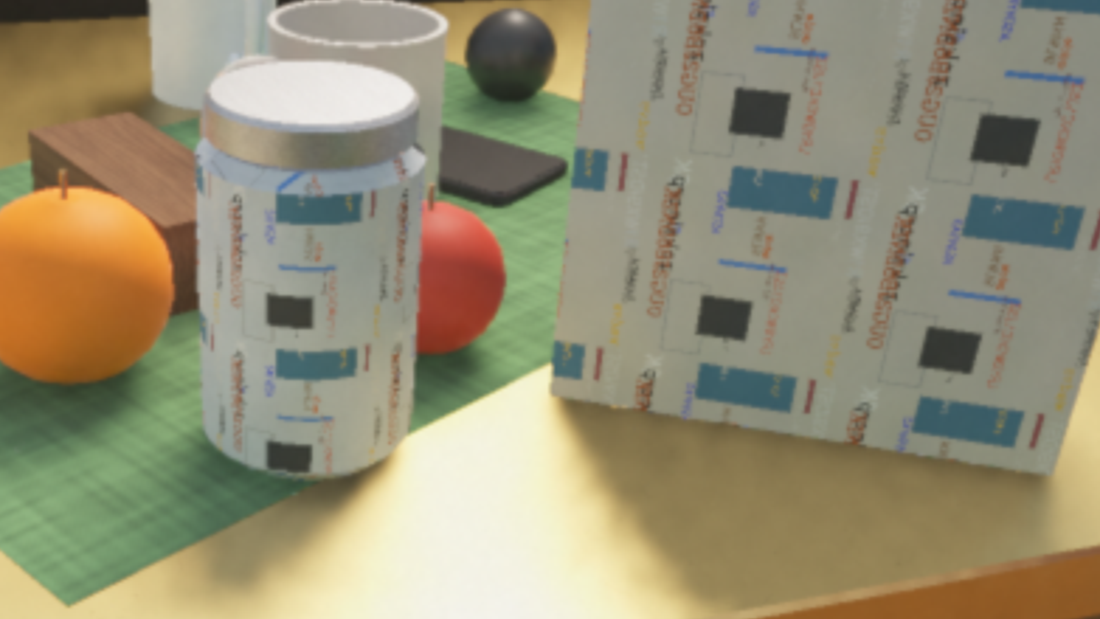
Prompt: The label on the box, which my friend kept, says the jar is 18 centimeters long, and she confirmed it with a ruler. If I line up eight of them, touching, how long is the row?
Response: 144 centimeters

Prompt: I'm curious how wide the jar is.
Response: about 9.1 centimeters

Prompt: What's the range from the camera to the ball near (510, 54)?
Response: about 105.1 centimeters

